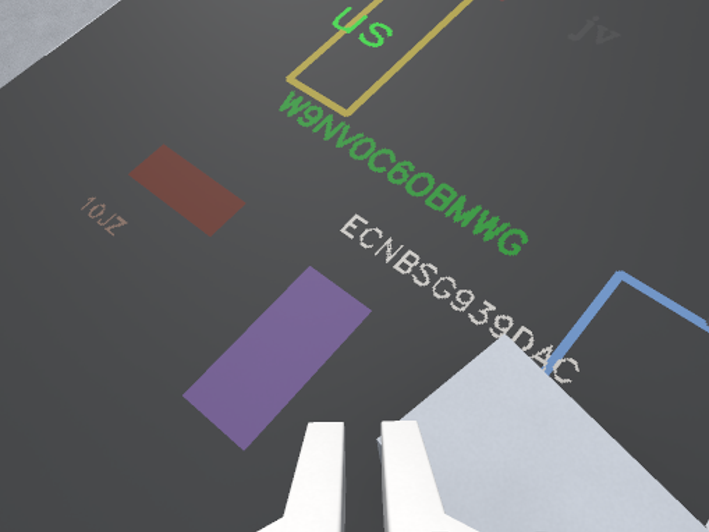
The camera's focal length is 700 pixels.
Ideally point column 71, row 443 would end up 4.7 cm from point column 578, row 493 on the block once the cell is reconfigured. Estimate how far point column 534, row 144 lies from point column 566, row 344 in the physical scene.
~6.3 cm
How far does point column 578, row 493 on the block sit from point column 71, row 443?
~11.7 cm
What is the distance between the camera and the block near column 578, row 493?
~13.3 cm
